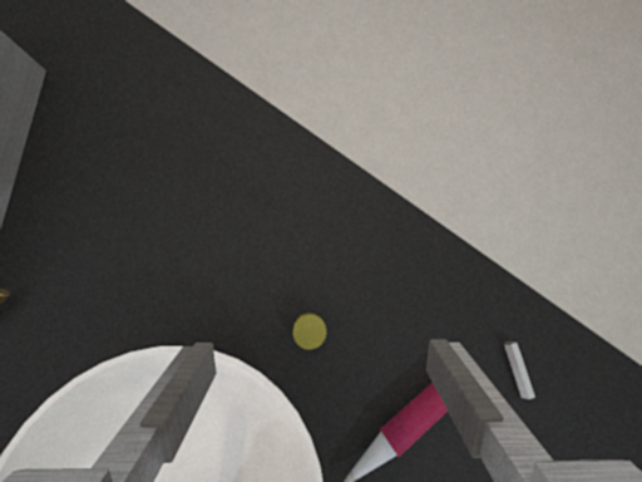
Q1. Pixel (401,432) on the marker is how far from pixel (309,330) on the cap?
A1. It's about 0.083 m.

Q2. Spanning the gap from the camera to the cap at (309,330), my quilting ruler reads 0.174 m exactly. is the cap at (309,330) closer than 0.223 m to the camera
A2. Yes.

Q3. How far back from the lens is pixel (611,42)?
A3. That's 1.403 m.

